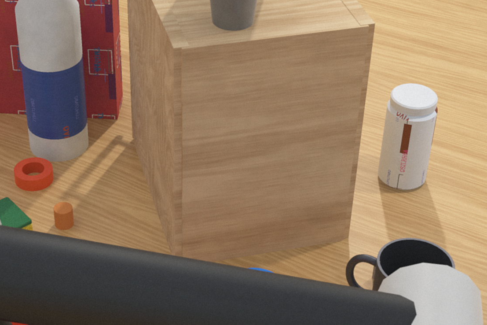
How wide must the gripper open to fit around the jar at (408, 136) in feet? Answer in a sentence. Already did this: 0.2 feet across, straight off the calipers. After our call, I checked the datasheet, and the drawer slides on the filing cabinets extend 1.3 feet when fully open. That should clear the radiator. Measured across, the jar at (408, 136) comes to 0.2 feet.
